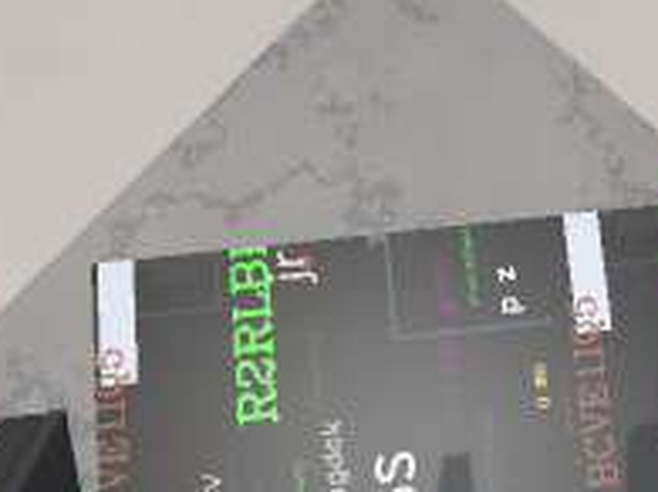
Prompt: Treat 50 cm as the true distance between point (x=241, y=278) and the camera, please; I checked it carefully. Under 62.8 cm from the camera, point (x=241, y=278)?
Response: Yes.

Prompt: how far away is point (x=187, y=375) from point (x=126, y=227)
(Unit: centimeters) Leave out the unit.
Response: 8.3

